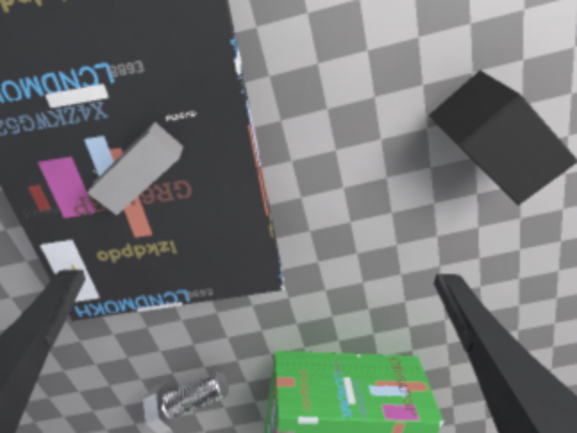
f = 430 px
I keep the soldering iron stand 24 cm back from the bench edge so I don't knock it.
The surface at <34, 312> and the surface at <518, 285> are 33.4 cm apart.
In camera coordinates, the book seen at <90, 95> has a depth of 21.2 cm.
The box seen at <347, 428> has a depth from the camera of 34 cm.
